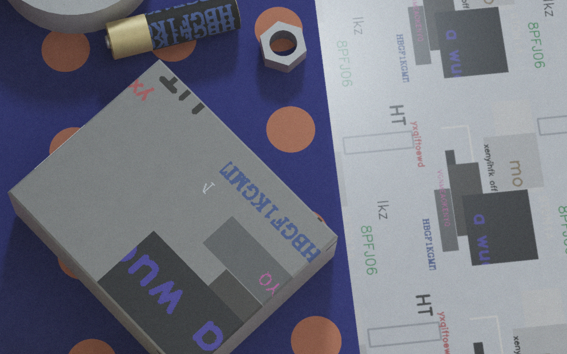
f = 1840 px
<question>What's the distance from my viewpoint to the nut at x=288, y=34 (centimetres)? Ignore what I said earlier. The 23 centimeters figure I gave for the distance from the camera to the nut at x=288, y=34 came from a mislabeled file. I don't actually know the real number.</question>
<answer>70.1 centimeters</answer>
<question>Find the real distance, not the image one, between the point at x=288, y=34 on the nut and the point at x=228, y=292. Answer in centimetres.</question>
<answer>11.2 centimeters</answer>
